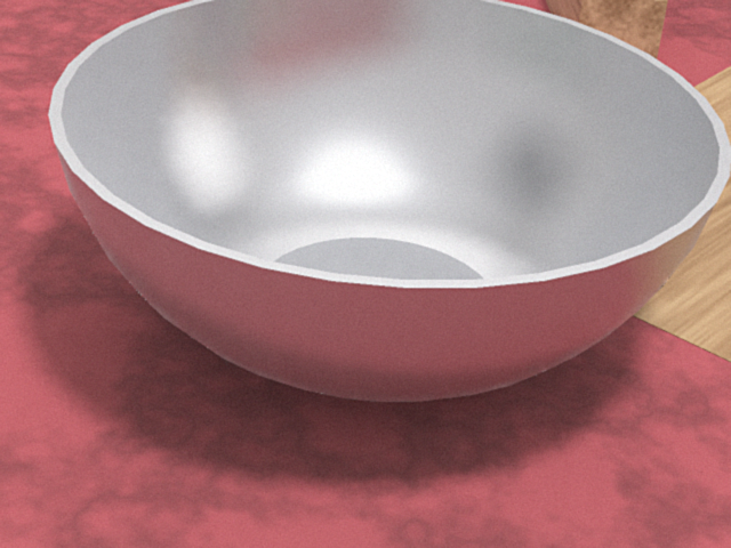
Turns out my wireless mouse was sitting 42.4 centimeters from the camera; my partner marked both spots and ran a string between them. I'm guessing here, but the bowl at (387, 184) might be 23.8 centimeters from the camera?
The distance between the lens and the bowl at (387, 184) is 44.7 centimeters.
